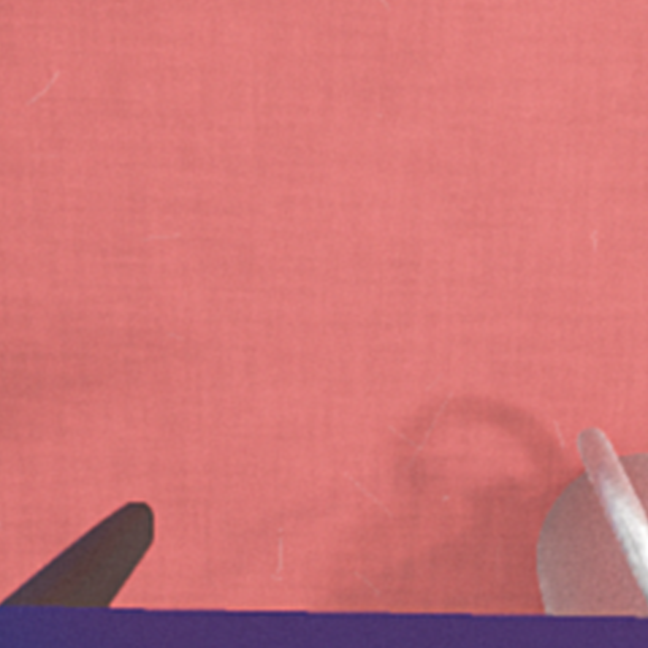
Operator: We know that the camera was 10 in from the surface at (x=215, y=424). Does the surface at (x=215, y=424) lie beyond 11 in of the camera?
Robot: Nope
